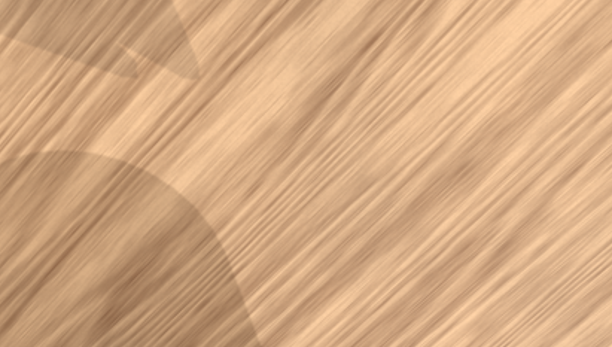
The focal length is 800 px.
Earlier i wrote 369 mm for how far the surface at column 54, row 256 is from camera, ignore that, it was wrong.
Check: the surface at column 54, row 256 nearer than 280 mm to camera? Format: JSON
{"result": true}
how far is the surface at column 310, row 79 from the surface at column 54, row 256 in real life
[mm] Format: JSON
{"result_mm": 91}
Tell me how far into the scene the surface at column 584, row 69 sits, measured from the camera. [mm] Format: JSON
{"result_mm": 210}
